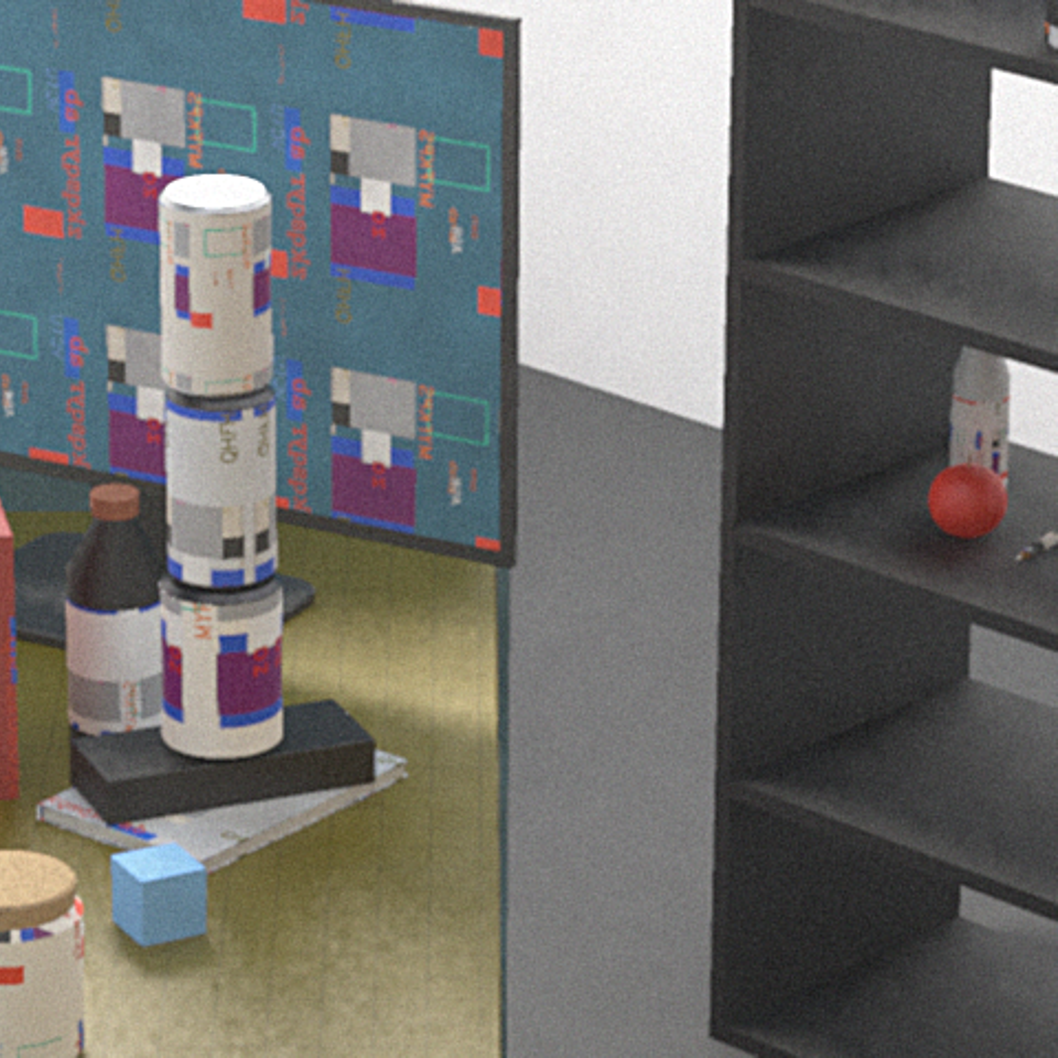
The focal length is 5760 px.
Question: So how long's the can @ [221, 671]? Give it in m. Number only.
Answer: 0.11

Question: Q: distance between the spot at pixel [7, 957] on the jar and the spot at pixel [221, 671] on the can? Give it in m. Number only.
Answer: 0.37

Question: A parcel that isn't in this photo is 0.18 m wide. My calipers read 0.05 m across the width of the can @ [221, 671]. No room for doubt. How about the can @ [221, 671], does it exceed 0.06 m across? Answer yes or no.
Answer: no

